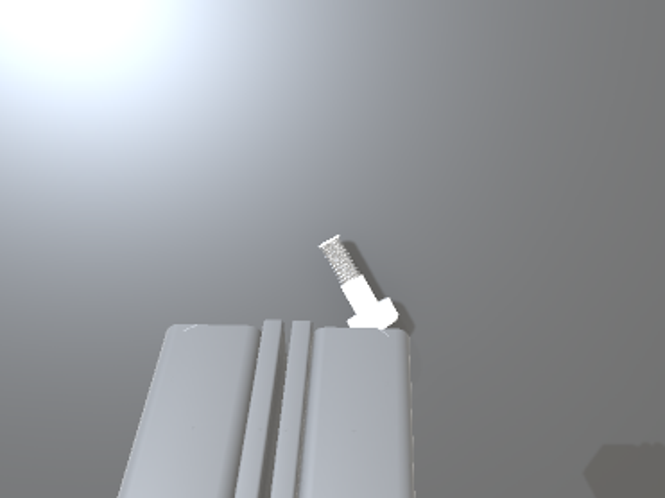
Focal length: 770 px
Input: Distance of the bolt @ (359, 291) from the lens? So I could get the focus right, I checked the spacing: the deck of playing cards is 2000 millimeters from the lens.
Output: 240 millimeters
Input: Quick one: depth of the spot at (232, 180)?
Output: 254 millimeters
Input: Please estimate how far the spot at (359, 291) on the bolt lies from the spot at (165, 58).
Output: 97 millimeters
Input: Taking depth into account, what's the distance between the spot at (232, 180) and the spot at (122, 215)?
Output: 38 millimeters
